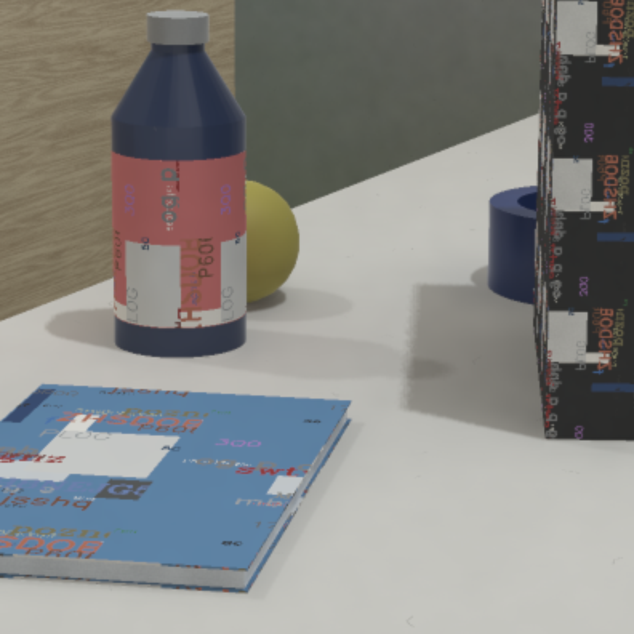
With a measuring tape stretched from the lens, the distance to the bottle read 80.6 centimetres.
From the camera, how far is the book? 65.9 centimetres
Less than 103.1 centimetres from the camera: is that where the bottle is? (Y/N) Y
